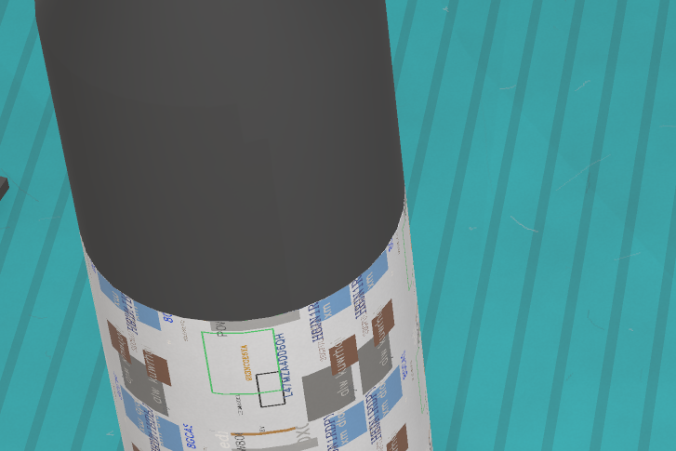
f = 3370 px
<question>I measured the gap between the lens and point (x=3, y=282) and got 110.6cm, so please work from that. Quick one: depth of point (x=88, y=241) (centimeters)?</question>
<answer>88.5</answer>
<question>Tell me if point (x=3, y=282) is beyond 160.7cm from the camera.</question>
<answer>No</answer>
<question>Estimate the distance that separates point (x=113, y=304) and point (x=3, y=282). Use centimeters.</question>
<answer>22.1</answer>
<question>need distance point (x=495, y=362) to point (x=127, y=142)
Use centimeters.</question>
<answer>25.9</answer>
